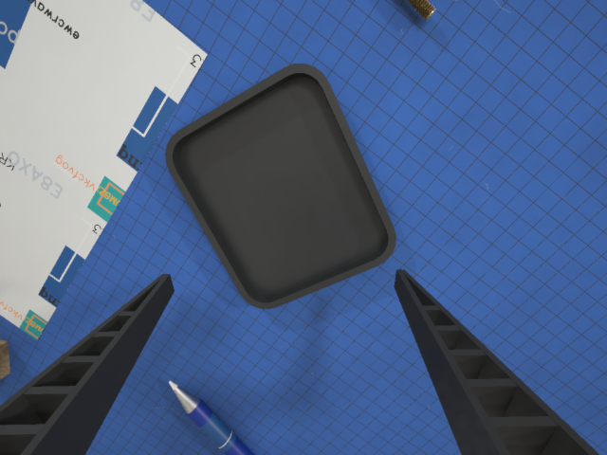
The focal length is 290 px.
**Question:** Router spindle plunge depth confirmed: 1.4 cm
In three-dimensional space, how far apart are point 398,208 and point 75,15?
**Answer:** 26 cm

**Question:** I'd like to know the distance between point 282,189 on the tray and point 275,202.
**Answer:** 1 cm

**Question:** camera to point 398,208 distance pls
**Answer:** 21 cm

